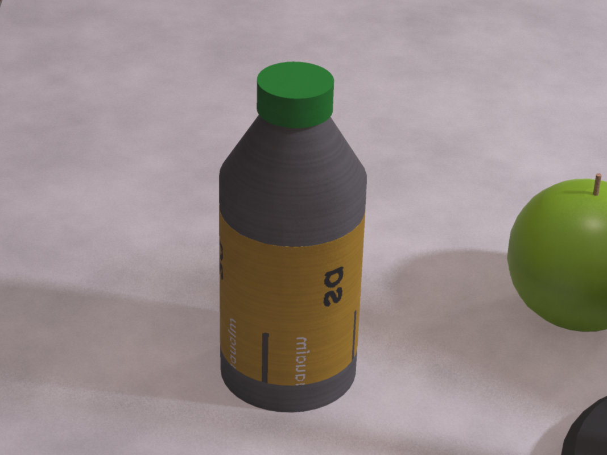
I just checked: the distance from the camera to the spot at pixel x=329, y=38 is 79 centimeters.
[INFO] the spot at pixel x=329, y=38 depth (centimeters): 79
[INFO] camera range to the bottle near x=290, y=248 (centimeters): 50.4
